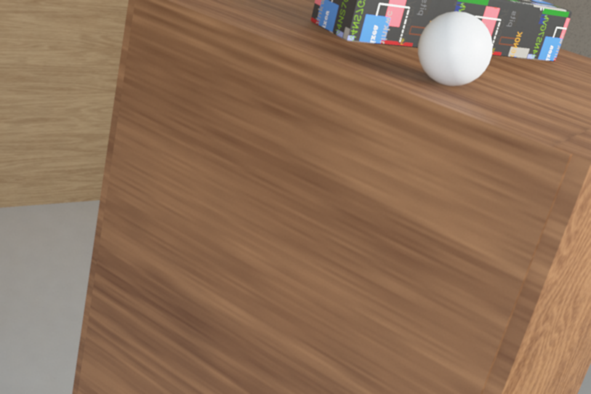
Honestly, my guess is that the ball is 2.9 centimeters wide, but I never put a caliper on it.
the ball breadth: 3.7 centimeters
